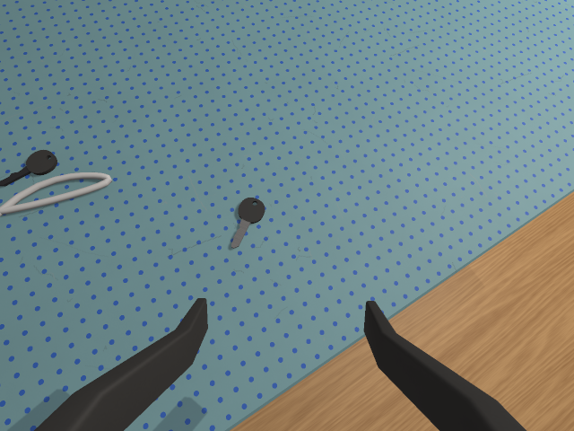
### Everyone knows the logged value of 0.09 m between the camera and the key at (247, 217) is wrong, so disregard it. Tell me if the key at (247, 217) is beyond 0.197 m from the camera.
Yes

